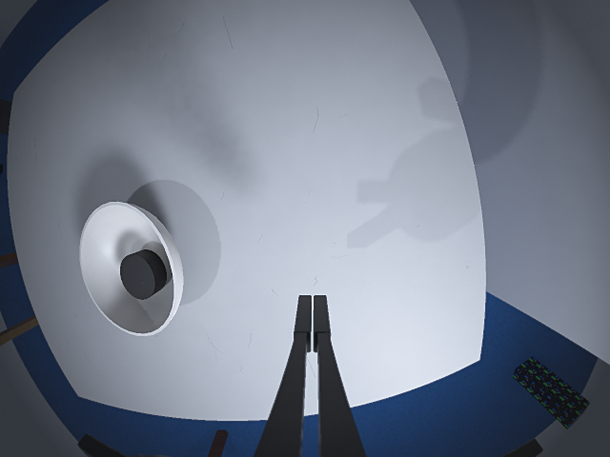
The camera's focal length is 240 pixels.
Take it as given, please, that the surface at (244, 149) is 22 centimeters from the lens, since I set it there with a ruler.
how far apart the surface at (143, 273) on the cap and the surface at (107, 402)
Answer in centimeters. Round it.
37 centimeters
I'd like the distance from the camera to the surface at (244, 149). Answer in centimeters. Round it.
22 centimeters
